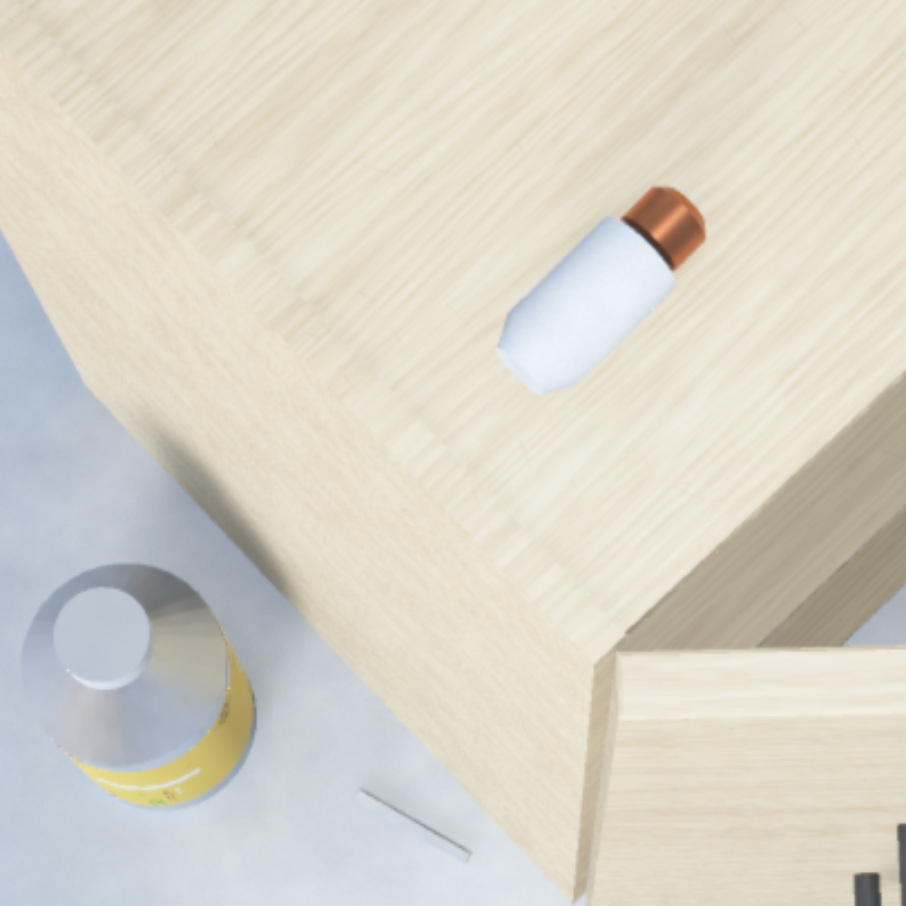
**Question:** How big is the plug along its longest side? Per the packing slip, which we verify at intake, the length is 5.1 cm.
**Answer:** 5.1 cm

